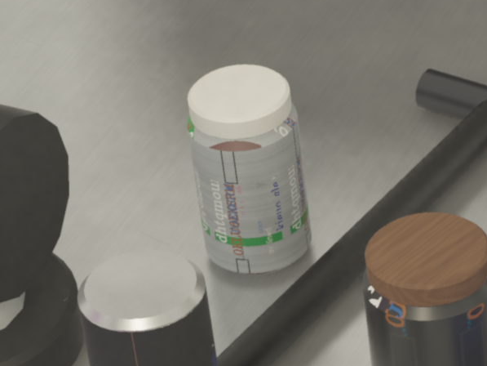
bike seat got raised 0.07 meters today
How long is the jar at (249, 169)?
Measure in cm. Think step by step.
Depth ~ 159.5 cm
Edge pixels: (234, 65), (264, 274)
Apparent span = sqrt((264 - 234)**2 + (274 - 65)**2) = 211 px
Focal length ~ 2740 px
Actual span = depth * apparent span / focal length = 159.5 * 211 / 2740 = 12.3 cm
